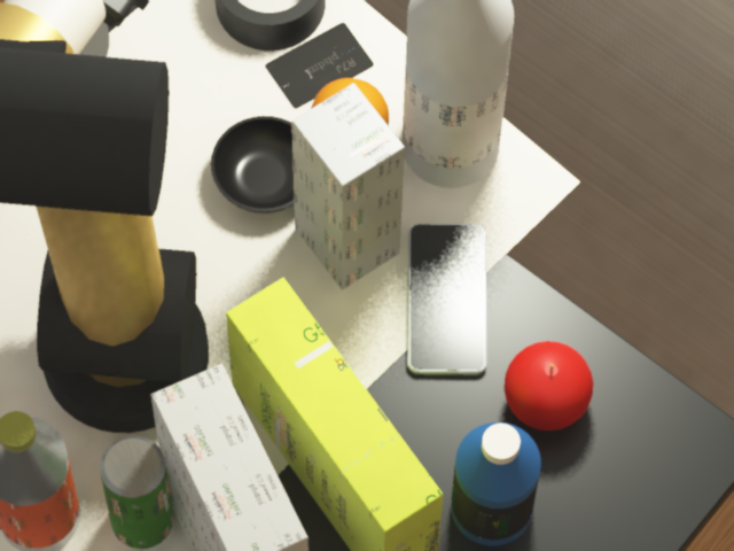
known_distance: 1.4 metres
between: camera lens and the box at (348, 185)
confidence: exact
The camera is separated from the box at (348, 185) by 1.4 metres.
